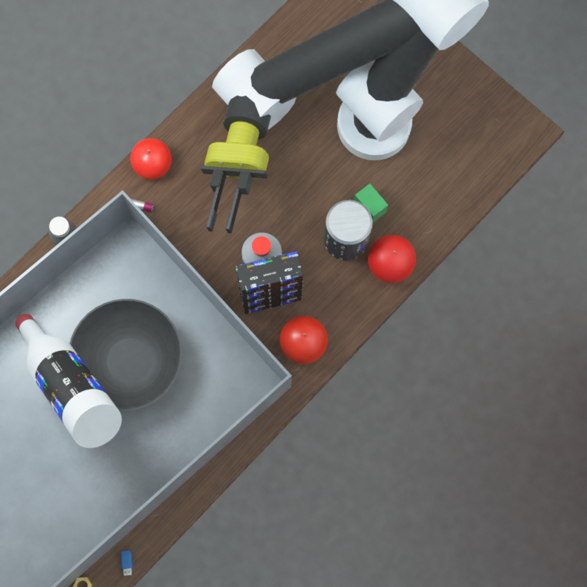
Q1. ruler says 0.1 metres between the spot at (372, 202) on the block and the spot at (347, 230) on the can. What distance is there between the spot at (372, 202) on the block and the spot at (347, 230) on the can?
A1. 0.1 metres

